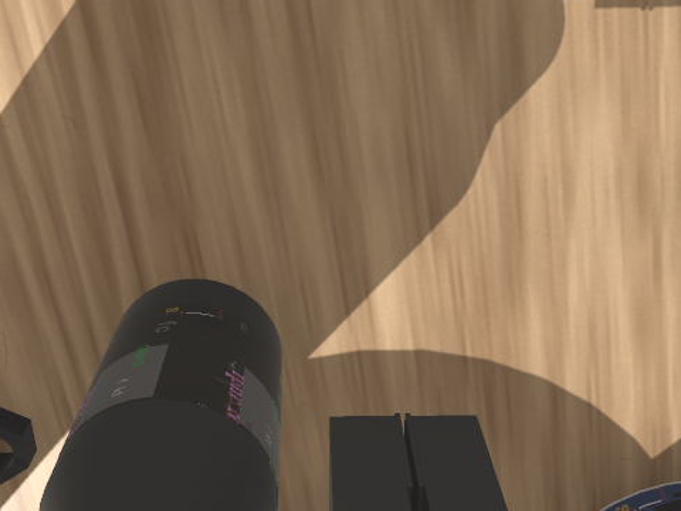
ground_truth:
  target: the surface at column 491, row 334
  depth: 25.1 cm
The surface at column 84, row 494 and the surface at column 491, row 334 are 13.2 cm apart.
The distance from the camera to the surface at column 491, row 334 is 25.1 cm.
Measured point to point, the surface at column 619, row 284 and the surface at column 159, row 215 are 13.2 cm apart.
